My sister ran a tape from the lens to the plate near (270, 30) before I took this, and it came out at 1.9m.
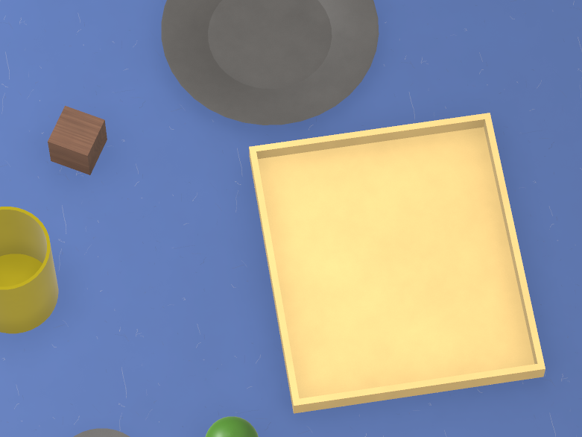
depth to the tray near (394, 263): 1.82m
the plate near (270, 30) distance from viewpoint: 1.9m
